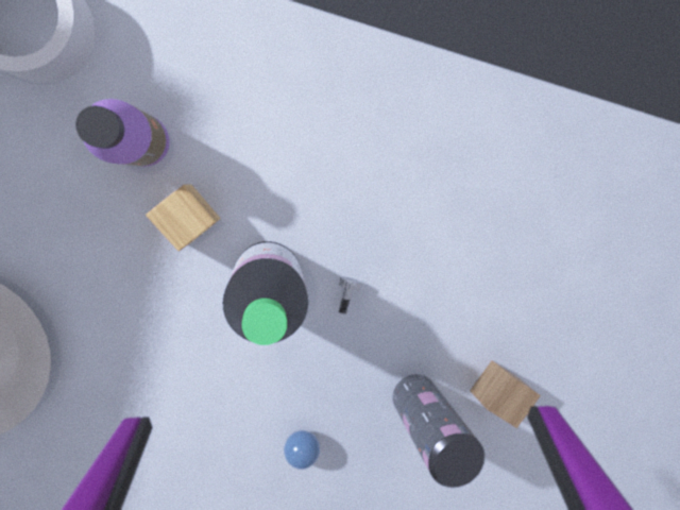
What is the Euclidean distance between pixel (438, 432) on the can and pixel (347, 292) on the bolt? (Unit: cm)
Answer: approximately 16.2 cm
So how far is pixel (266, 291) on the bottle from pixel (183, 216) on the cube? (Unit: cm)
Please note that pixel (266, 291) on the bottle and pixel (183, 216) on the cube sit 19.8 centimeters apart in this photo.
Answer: 19.8 cm
